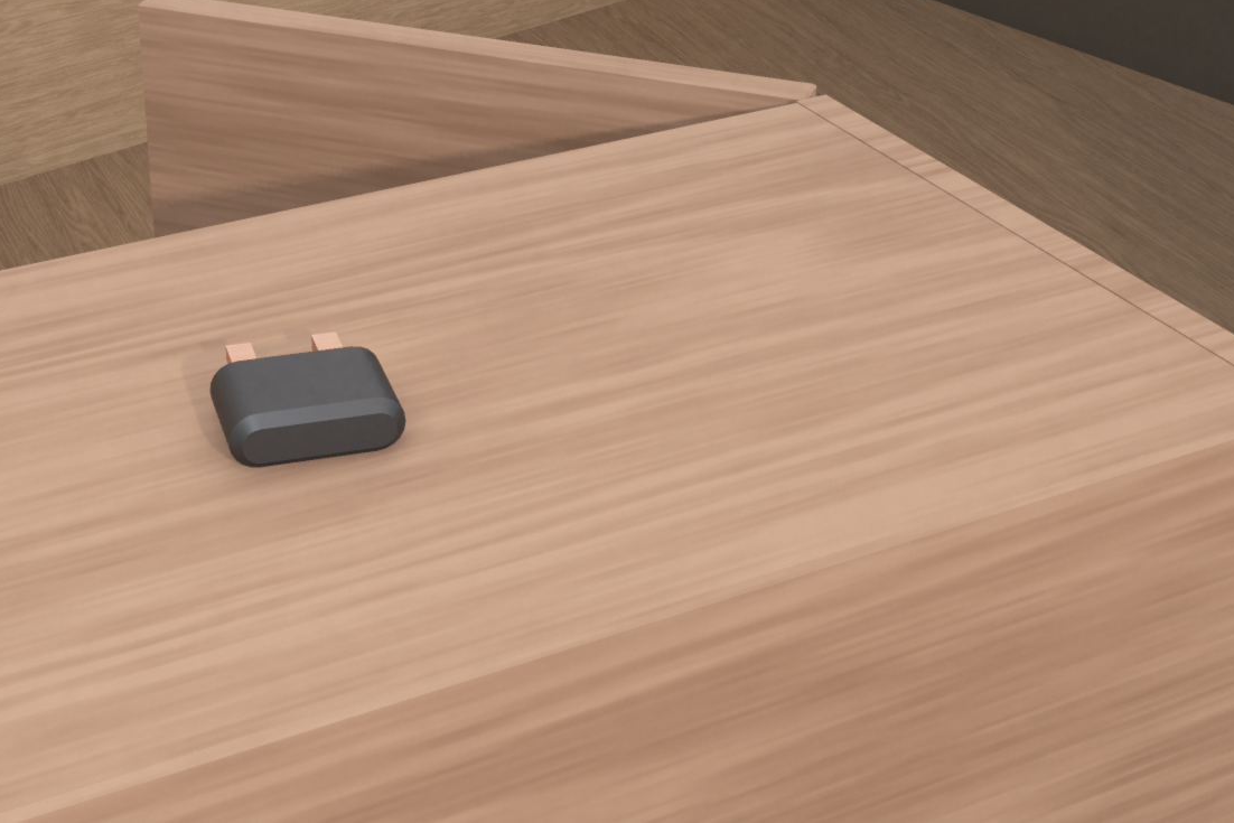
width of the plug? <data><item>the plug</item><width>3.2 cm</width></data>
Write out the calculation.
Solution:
Physical span ≈ 3.2 cm (from the question)
No estimate is needed, so the answer is 3.2 cm.
